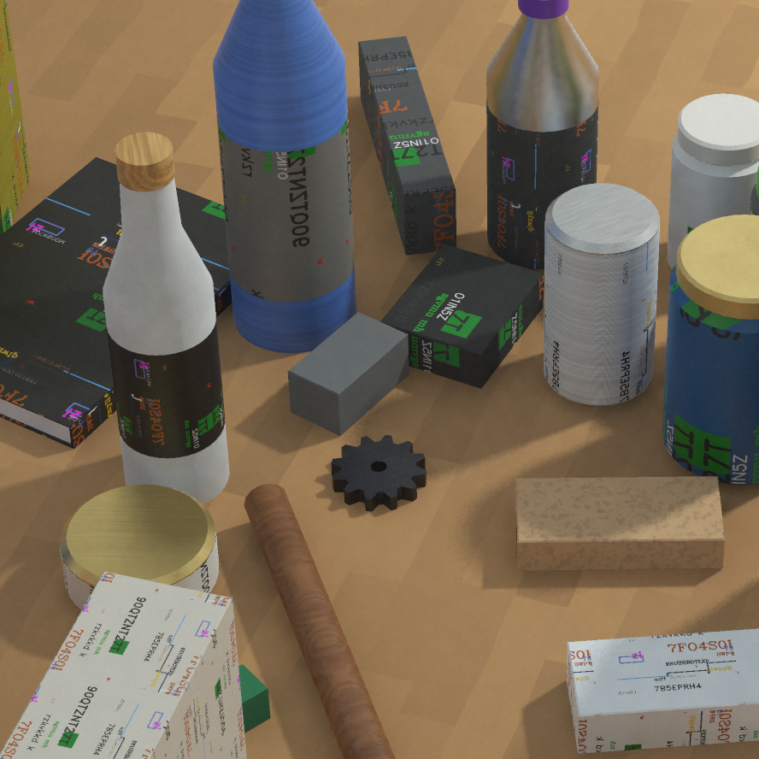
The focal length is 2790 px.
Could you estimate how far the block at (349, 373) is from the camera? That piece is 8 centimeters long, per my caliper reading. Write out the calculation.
Physical size ≈ 8.0 cm, as given
Endpoints: (300, 416), (397, 329)
Size in pixels = √((397 − 300)² + (416 − 329)²) = 130 px
Distance = focal length × physical size ÷ size in pixels = 2790 × 8.0 ÷ 130 = 171.7 cm
